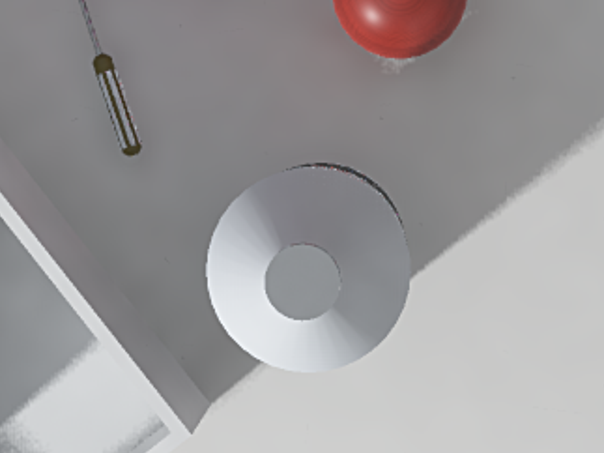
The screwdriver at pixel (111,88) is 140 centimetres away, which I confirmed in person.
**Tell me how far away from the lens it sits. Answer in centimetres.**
140 centimetres

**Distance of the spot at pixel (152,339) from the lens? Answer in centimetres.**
Around 139.2 centimetres

